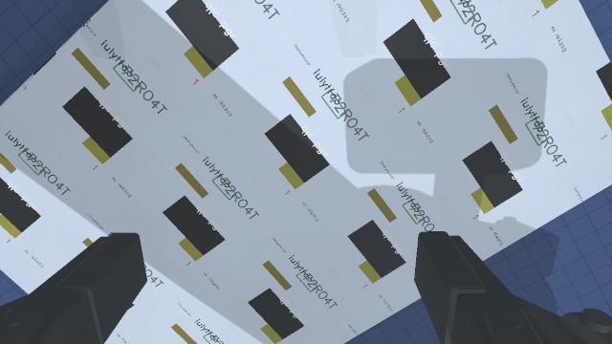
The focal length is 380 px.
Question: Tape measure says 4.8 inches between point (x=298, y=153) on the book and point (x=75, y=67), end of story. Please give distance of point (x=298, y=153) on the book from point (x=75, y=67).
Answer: 4.8 inches.

